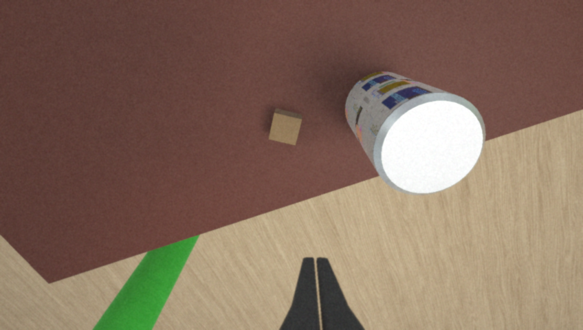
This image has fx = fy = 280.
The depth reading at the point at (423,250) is 131.8 centimeters.
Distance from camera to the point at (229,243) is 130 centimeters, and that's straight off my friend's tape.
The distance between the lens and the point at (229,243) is 130 centimeters.
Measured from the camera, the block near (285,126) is 26.5 centimeters away.
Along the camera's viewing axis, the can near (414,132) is 16 centimeters out.
